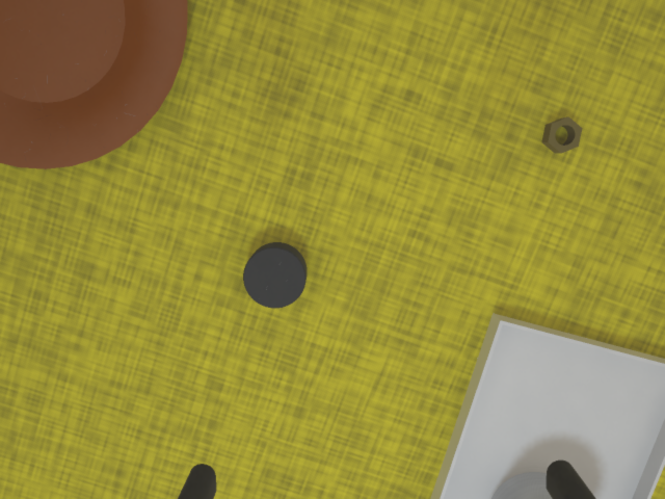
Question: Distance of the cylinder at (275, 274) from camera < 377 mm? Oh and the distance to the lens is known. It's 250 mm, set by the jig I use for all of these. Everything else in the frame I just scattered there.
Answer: yes

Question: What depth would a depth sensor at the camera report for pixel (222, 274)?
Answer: about 265 mm

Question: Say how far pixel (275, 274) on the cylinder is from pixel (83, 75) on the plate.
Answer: about 127 mm

